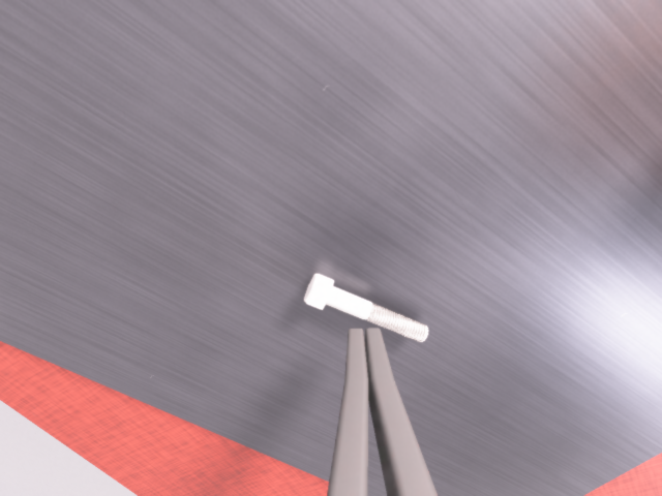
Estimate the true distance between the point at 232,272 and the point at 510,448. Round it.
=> Estimated: 18 cm.
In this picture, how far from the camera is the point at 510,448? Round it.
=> Somewhere near 18 cm.
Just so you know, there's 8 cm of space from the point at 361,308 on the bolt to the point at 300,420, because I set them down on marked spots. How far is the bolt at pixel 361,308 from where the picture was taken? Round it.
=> It's 12 cm away.
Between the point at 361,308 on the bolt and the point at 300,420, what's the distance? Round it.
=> Using the given value, 8 cm.
